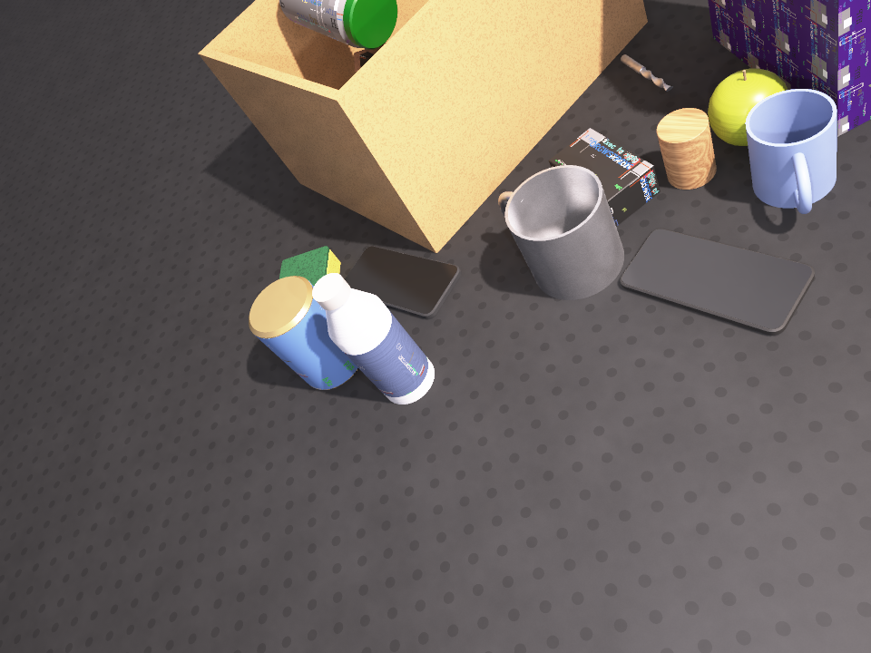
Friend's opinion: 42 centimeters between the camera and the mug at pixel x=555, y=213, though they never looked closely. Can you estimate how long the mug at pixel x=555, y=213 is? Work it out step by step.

Depth ≈ 66.6 cm
Endpoints: (538, 172), (598, 292)
Size in the image = √((598 − 538)² + (292 − 172)²) = 134 px
Focal length ≈ 710 px
True size = depth × size in the image / focal length = 66.6 × 134 / 710 = 12.6 cm
